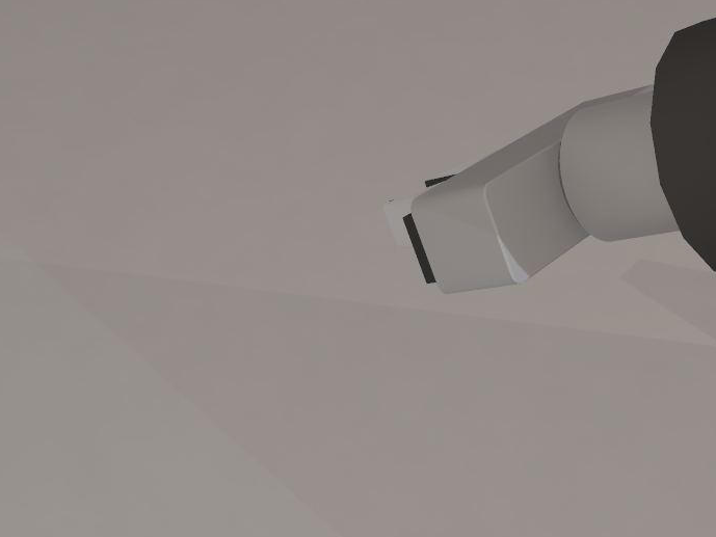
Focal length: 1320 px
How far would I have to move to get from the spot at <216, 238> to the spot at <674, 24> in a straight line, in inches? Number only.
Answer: 28.4
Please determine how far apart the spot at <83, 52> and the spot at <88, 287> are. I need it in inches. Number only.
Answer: 16.6
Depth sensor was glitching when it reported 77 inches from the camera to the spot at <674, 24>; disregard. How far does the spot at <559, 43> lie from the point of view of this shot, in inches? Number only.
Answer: 70.3
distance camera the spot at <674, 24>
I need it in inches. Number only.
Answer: 71.2
